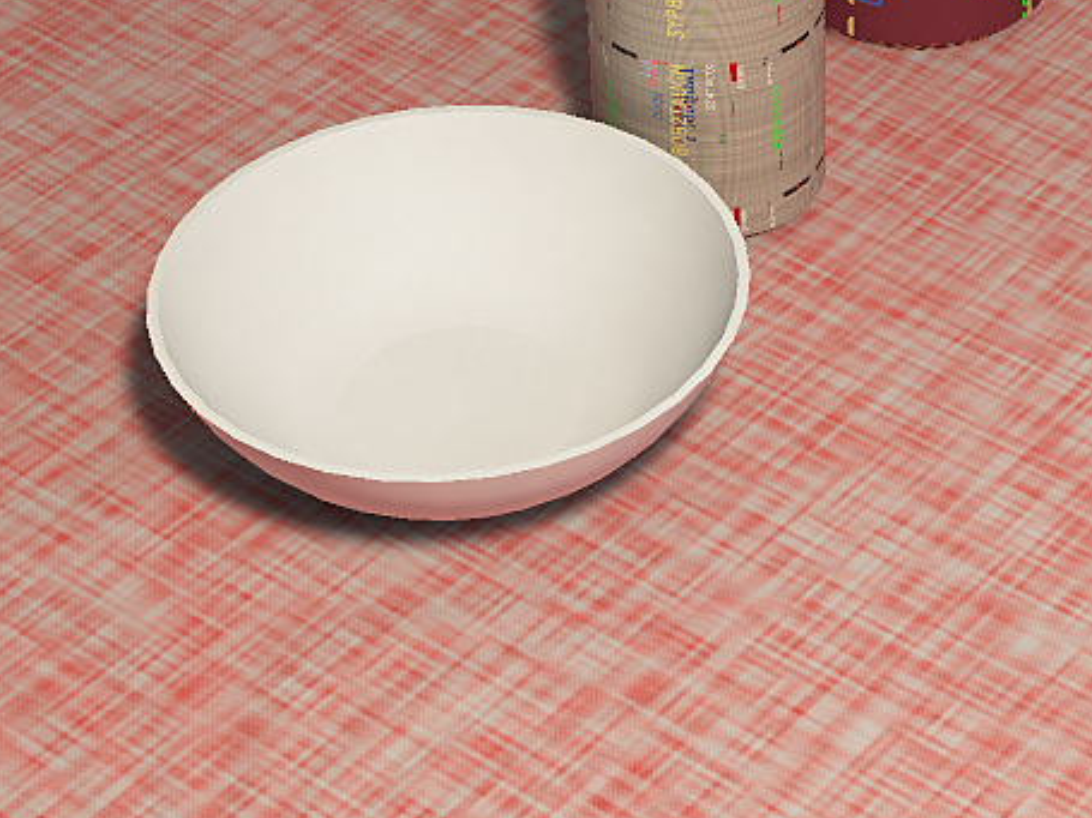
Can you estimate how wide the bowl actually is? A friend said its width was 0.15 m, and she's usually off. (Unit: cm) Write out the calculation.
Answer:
Distance ~ 99.1 cm
Endpoints: (147, 313), (742, 313)
Size in pixels = 742 - 147 = 595 px
Focal length ~ 3750 px
Real size = distance * size in pixels / focal length = 99.1 * 595 / 3750 = 15.7 cm
